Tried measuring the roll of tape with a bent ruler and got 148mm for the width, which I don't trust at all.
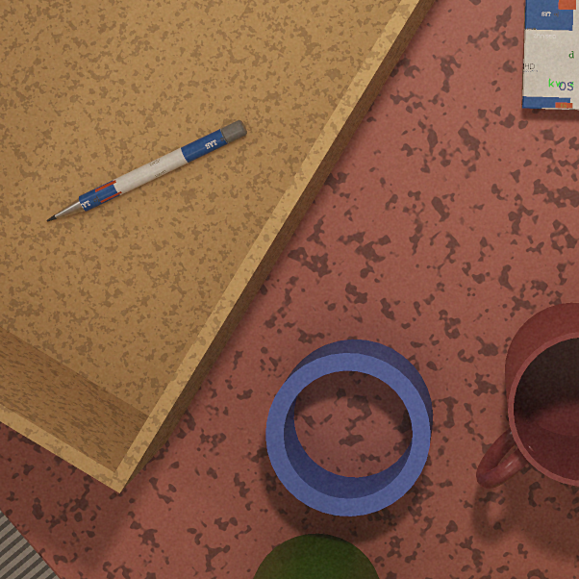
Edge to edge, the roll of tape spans 96mm.
